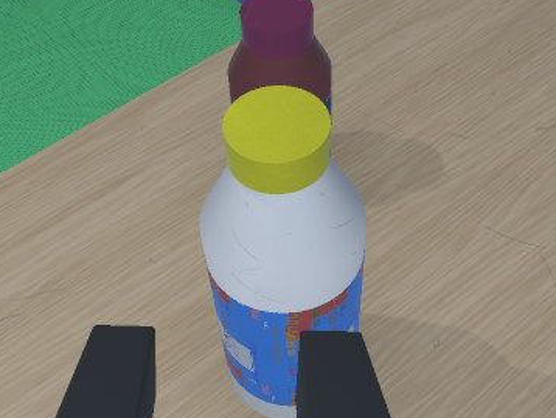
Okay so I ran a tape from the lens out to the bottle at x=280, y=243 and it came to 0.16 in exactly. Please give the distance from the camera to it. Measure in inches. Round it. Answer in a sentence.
Roughly 9 in. The 0.16 in figure must have the wrong number or unit.
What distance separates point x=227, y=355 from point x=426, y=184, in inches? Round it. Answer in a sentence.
My estimate is 6 in.
